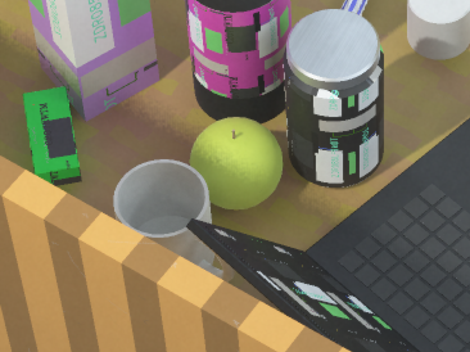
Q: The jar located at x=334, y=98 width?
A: 0.3 feet
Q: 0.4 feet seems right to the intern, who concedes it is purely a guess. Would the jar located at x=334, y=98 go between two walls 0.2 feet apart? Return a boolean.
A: False
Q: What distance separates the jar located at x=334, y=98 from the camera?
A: 5.9 feet
